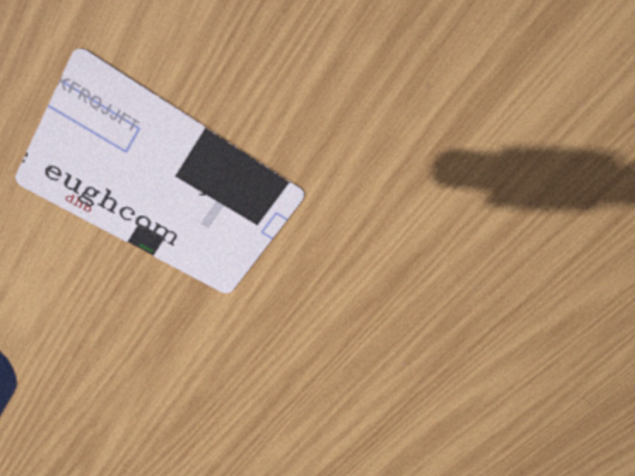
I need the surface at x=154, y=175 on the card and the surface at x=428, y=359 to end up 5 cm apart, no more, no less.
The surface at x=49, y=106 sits 16.7 cm from the camera.
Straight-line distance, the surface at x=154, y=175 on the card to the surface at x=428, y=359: 14 cm.
